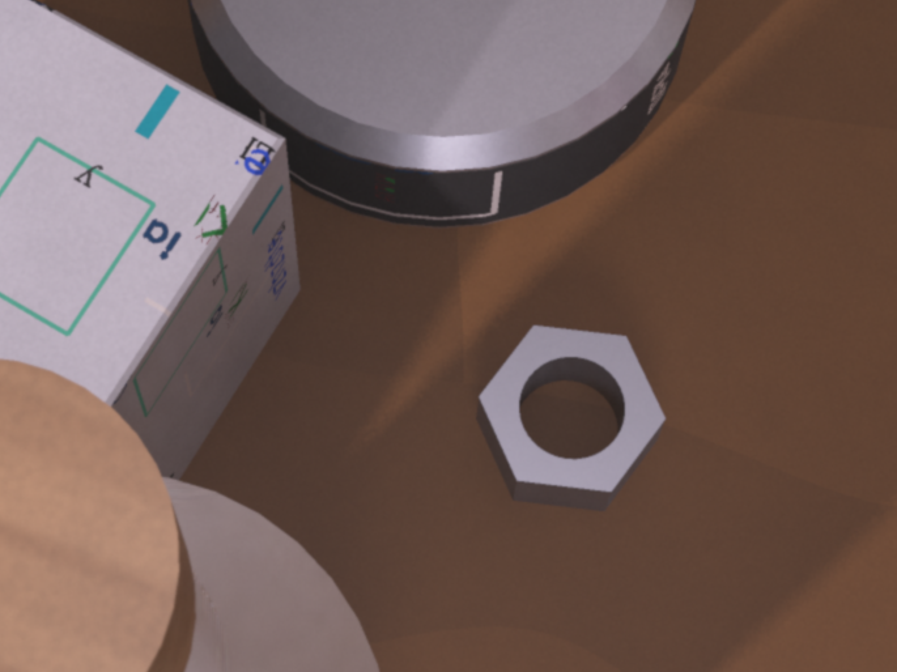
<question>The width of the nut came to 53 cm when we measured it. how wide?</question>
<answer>Roughly 2.9 cm. The 53 cm figure must have the wrong number or unit.</answer>
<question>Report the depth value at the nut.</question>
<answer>about 41.3 cm</answer>
